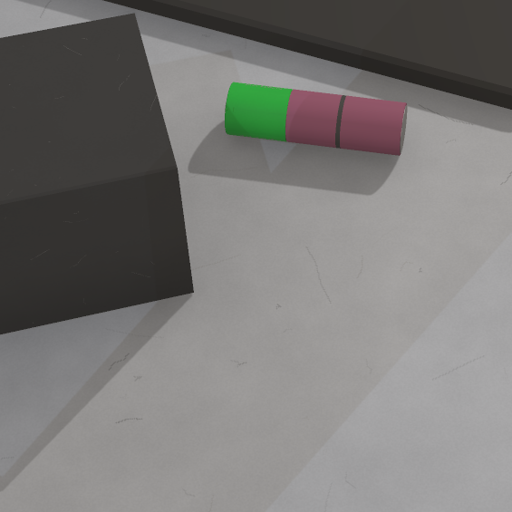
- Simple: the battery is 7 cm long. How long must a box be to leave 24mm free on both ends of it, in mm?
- 118mm
